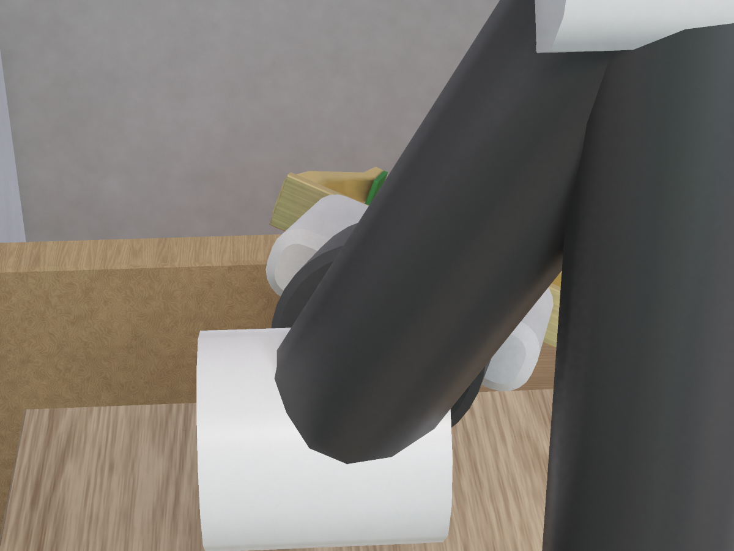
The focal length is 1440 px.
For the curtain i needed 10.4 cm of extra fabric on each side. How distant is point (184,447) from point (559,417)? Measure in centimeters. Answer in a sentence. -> They're about 73.8 cm apart.
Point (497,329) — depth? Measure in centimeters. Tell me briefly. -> Maybe 31.6 cm.
